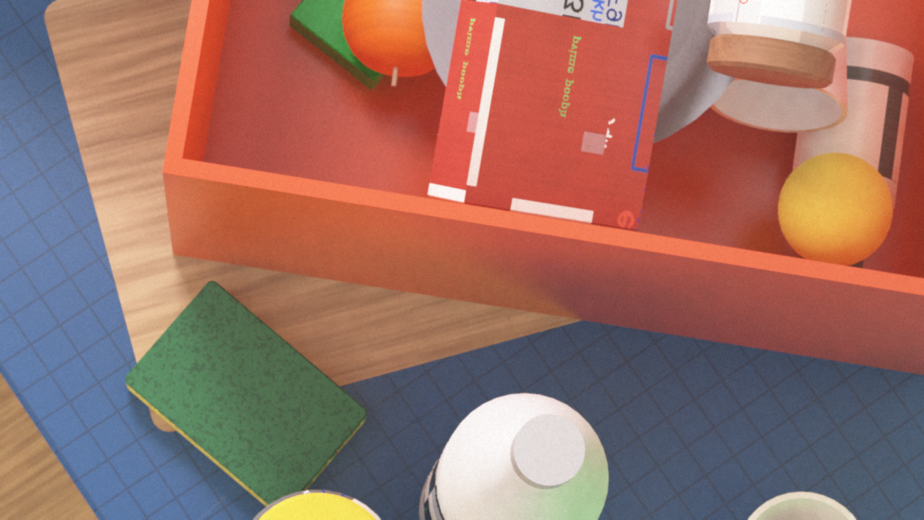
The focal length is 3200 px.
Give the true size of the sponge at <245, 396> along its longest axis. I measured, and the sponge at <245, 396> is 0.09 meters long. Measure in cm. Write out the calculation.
Actual span = 9.0 cm (as stated)
There's nothing to calculate: the length is 9.0 cm.
